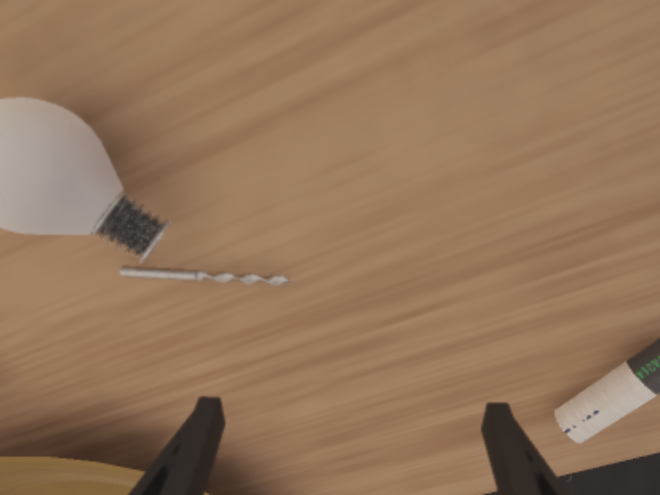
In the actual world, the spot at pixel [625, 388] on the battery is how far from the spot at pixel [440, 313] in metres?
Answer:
Roughly 0.072 m.
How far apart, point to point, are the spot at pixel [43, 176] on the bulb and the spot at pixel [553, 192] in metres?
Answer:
Roughly 0.129 m.
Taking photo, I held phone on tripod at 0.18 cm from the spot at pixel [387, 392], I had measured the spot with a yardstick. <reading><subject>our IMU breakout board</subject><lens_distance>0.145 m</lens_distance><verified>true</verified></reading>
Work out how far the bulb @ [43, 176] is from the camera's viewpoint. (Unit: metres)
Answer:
Roughly 0.103 m.
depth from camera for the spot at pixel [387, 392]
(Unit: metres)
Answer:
About 0.176 m, going by the photo. Is 0.18 cm a typo?
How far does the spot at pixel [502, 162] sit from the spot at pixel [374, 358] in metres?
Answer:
Roughly 0.083 m.
